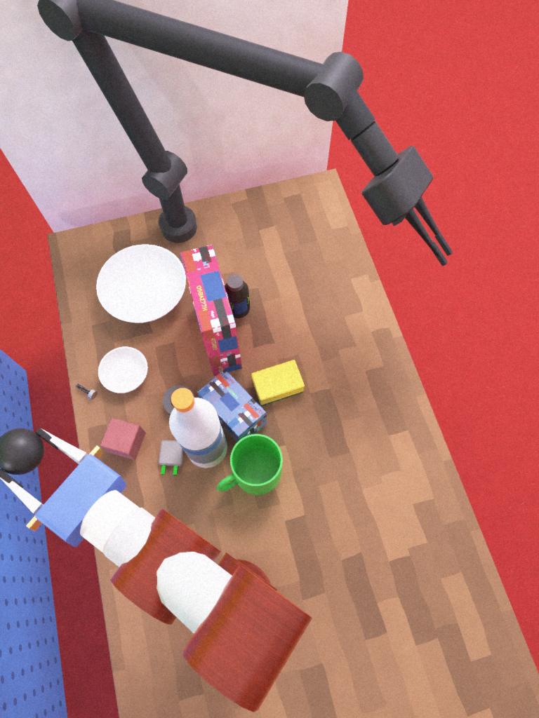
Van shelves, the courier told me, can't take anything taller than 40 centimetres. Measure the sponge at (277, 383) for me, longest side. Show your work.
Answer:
Depth: about 104.1 cm
Edge pixels: (255, 390), (299, 375)
Size in the image = sqrt((299 - 255)^2 + (390 - 375)^2) = 46 px
Focal length: about 550 px
Actual size = depth * size in the image / focal length = 104.1 * 46 / 550 = 8.7 cm
